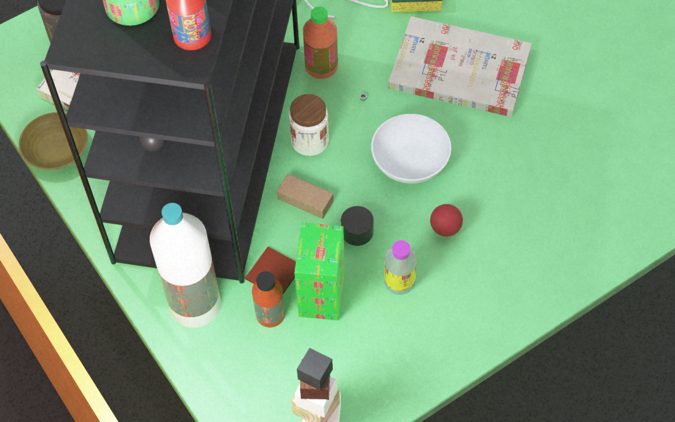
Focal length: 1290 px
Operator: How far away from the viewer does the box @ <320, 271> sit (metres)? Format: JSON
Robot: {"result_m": 2.03}
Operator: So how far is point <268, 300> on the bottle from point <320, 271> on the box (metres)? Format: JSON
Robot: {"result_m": 0.11}
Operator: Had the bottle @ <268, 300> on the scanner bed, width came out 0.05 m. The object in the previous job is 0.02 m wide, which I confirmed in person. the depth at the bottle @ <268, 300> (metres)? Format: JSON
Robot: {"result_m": 2.14}
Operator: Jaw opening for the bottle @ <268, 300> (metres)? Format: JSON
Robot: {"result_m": 0.05}
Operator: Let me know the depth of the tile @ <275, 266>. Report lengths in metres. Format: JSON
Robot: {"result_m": 2.28}
